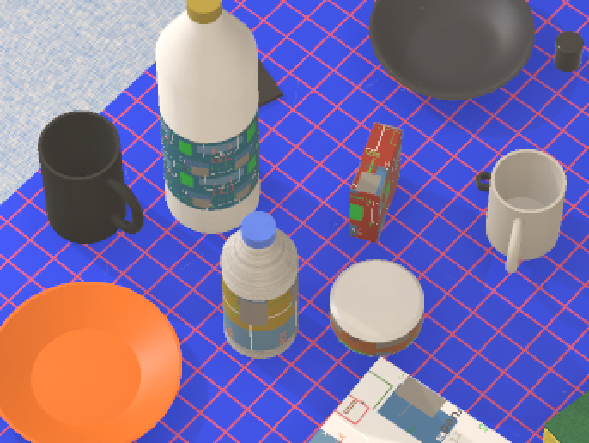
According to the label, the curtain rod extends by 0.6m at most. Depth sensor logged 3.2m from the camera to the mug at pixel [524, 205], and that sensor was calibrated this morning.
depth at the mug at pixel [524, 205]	3.2m.
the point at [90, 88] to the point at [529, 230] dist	1.5m.
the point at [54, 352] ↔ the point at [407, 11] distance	0.6m.
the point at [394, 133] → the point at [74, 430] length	0.5m.
